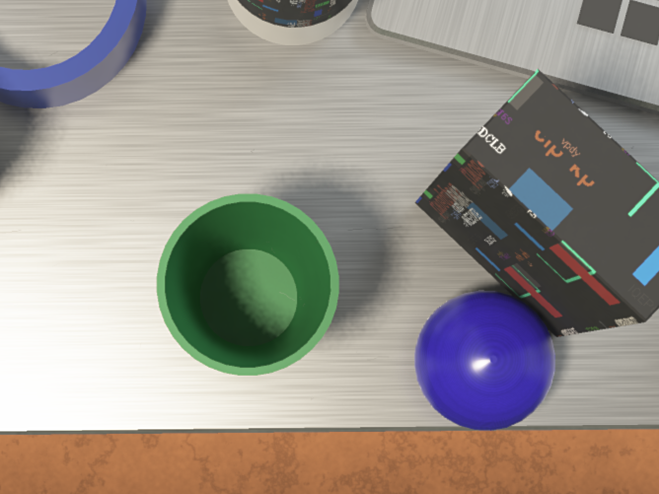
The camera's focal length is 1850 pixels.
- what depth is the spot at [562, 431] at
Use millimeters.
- Estimated at 1635 mm.
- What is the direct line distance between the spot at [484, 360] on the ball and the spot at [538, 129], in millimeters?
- Looks like 144 mm.
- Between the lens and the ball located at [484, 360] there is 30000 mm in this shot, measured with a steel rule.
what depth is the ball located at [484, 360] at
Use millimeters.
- That 30000 mm doesn't fit this picture. I'd estimate 730 mm.
